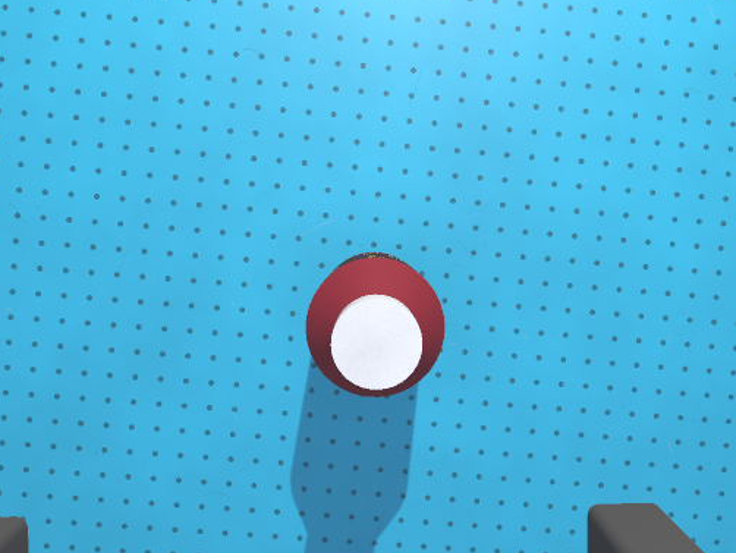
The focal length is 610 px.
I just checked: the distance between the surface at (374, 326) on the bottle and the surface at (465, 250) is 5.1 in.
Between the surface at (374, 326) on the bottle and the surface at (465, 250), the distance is 5.1 in.
